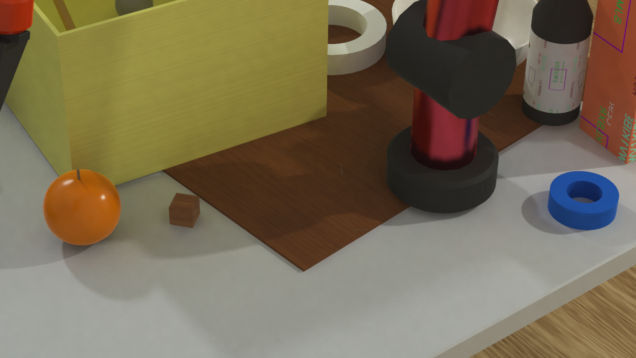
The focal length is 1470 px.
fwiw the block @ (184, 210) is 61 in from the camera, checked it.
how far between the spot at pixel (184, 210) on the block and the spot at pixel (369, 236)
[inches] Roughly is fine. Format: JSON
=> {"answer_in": 8}
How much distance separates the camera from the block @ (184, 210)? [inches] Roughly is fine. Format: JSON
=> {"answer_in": 61}
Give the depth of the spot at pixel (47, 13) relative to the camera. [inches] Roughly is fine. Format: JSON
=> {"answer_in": 74}
